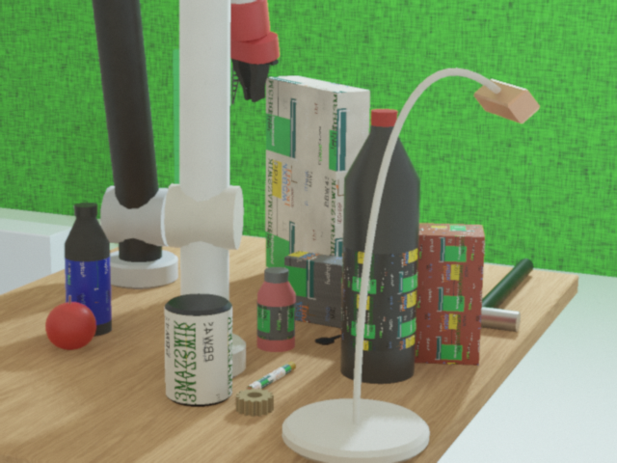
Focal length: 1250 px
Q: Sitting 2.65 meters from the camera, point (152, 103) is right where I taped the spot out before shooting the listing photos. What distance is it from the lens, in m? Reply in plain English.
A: Point (152, 103) is at a depth of 2.65 meters.
